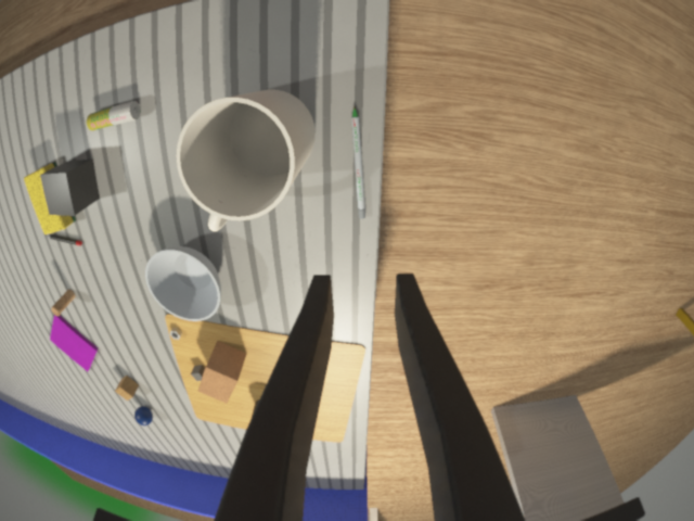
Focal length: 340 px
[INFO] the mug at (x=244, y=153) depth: 0.319 m
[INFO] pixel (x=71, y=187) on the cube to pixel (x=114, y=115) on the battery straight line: 0.098 m
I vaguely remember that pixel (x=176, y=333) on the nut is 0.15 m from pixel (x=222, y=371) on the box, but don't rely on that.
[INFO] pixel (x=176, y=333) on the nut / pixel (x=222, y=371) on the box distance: 0.096 m
